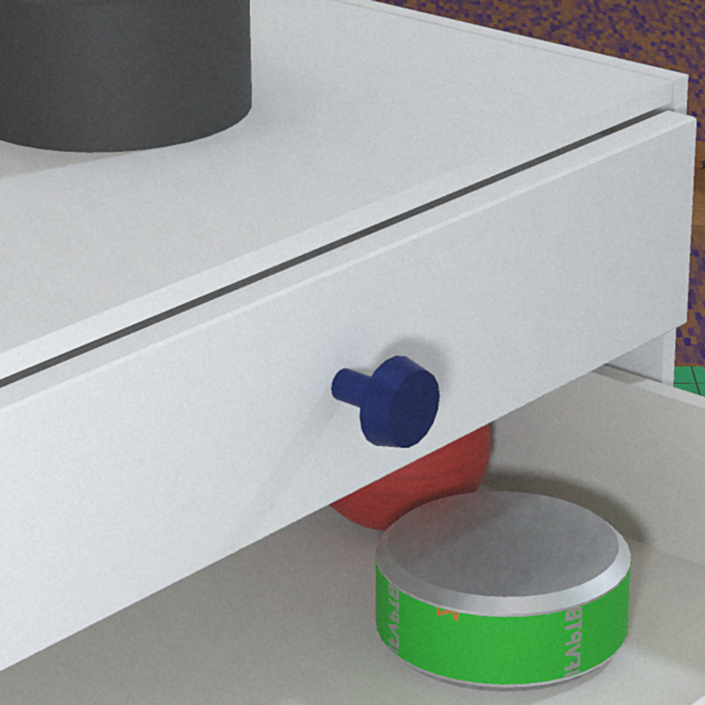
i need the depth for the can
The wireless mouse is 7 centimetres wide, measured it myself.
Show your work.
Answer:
Real size ≈ 8.4 cm
Edges: (375, 591), (629, 591)
Apparent size = 629 − 375 = 254 px
Focal length ≈ 2740 px
Distance = focal length × real size / apparent size = 2740 × 8.4 / 254 = 90.6 cm
